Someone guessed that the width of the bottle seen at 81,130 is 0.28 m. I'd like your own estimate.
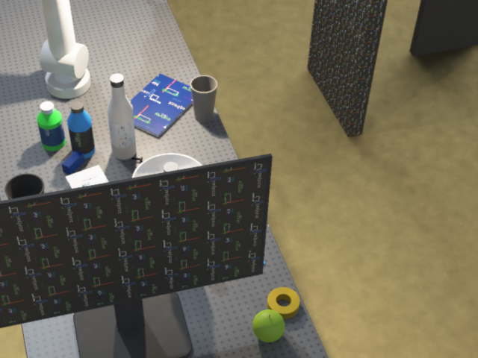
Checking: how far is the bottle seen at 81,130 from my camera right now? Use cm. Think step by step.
Physical span ≈ 5.6 cm
Edge pixels: (68, 131), (92, 128)
Span in pixels = sqrt((92 - 68)^2 + (131 - 128)^2) = 24 px
Focal length ≈ 820 px
Distance from the camera = focal length * physical span / span in pixels = 820 * 5.6 / 24 = 191.3 cm
